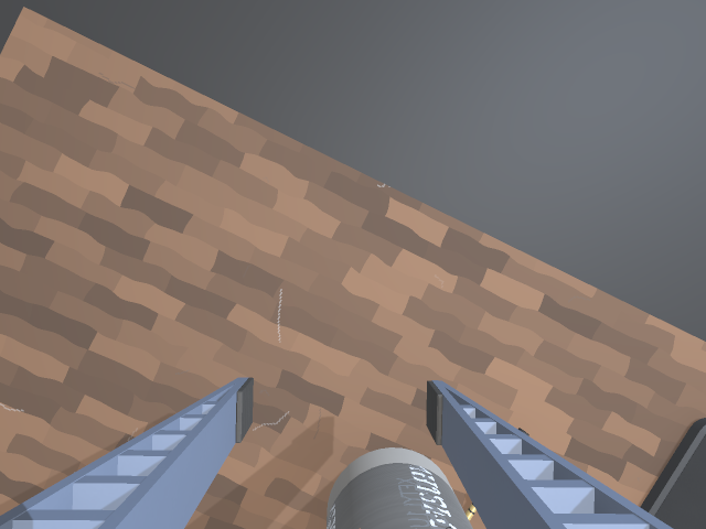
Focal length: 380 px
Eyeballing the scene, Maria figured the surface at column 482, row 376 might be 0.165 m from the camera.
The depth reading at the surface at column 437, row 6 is 0.196 m.
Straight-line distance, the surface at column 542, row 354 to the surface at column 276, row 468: 0.151 m.
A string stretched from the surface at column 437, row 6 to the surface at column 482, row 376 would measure 0.194 m.
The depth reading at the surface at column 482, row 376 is 0.199 m.
